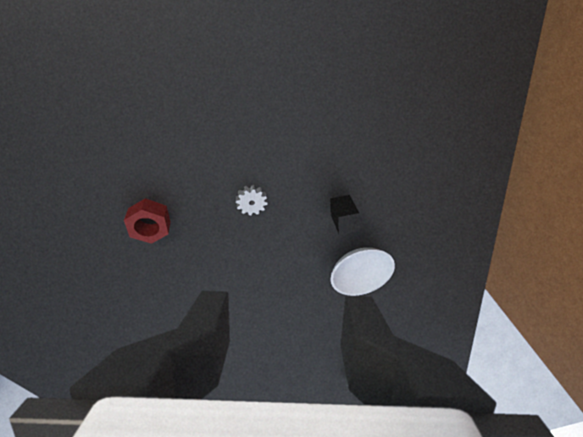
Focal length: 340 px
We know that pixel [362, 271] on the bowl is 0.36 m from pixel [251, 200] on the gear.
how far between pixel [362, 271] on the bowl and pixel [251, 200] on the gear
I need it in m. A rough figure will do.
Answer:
0.36
